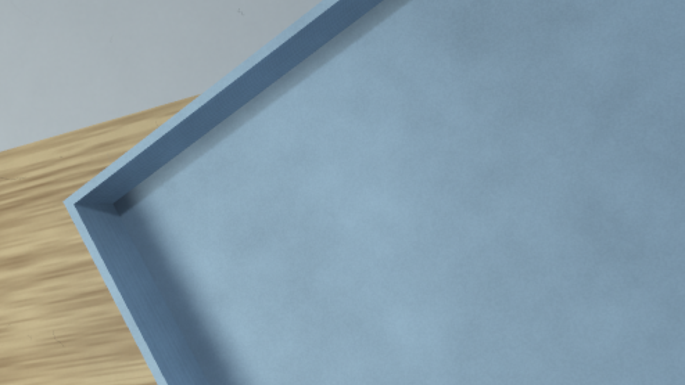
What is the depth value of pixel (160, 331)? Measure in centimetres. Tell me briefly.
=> Somewhere near 22.2 centimetres.
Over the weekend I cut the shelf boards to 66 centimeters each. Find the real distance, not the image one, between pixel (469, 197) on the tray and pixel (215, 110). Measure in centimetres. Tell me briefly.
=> The distance is about 10.2 centimetres.
